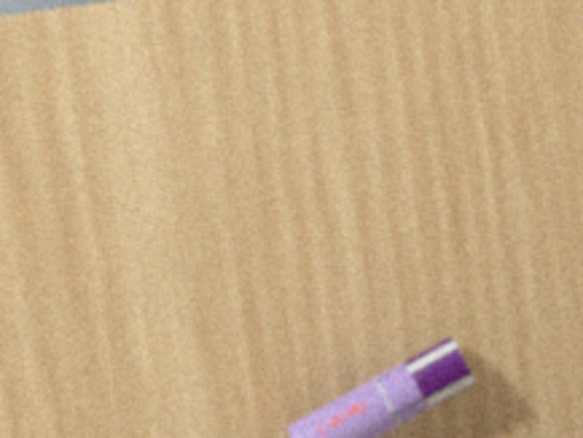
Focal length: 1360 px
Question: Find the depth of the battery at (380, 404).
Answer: About 0.456 m.

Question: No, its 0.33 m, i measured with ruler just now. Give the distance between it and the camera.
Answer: It's 0.33 m, as stated.

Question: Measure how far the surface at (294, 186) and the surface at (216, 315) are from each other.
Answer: Straight line: 0.038 m.

